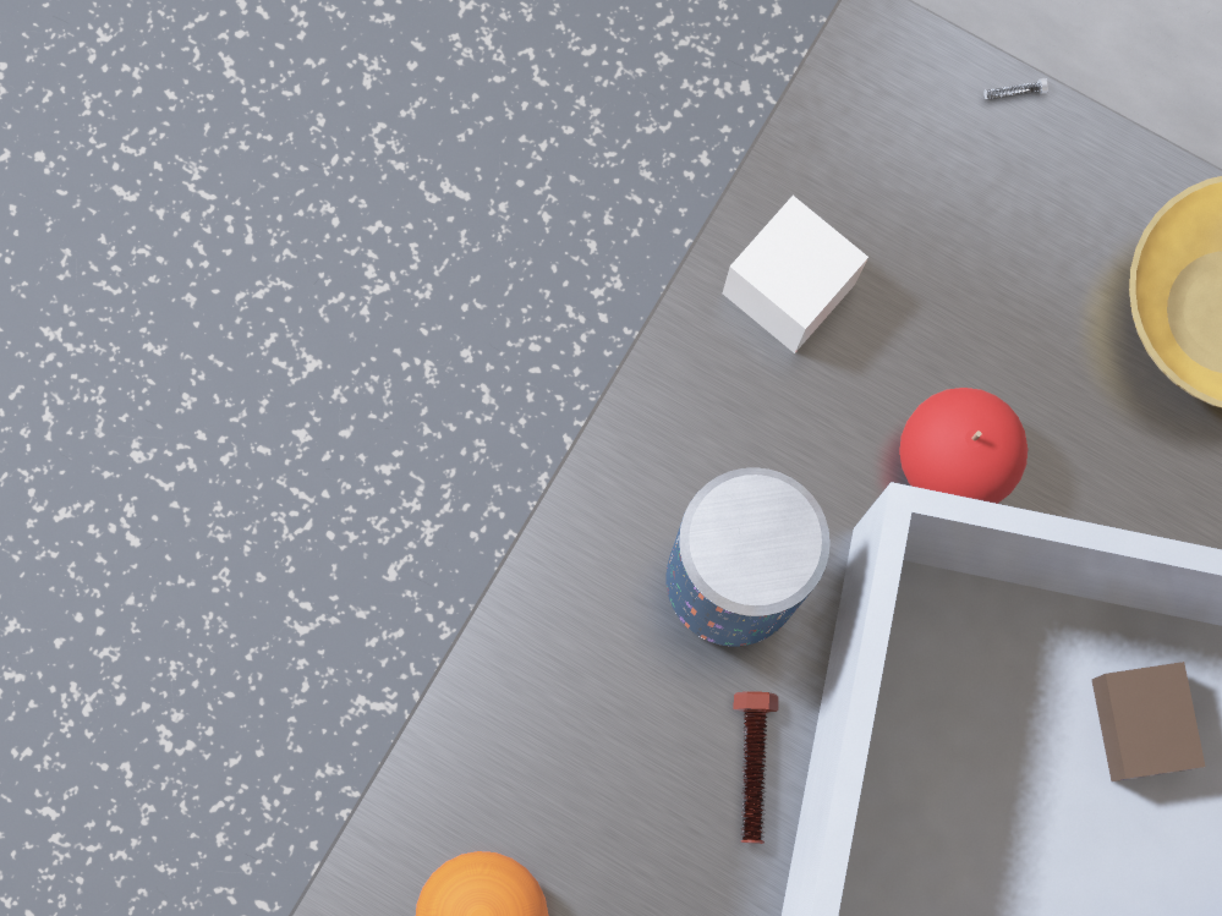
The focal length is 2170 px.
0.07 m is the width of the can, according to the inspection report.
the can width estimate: 0.07 m
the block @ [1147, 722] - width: 0.05 m
